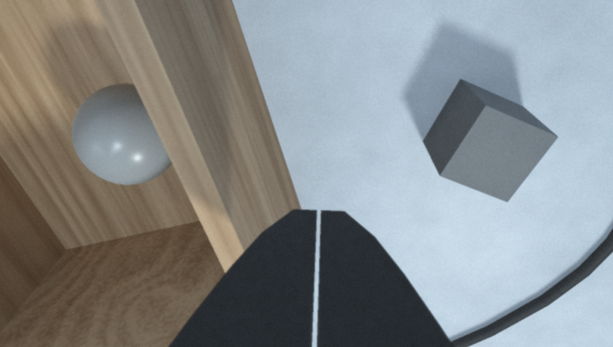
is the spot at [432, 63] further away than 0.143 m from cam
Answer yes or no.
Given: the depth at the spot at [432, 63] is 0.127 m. no
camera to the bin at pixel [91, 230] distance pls approx. 0.158 m
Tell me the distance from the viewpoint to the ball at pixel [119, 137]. approx. 0.109 m
